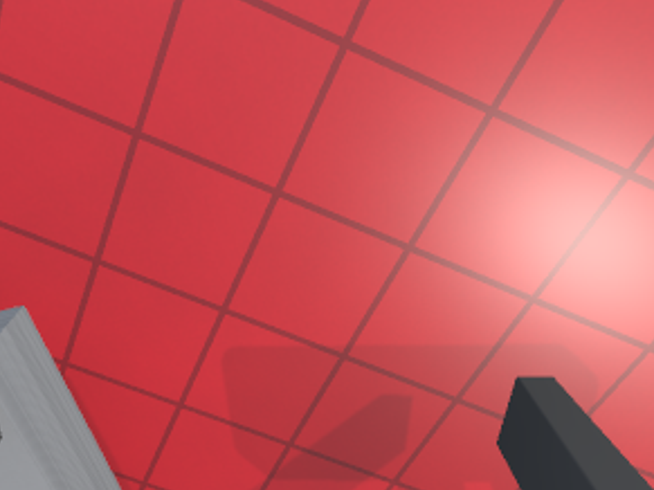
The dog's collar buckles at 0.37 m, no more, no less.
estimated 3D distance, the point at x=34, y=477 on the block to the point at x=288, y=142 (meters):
0.08
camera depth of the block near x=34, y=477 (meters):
0.09
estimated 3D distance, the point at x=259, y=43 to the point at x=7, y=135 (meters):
0.05
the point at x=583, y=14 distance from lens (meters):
0.09
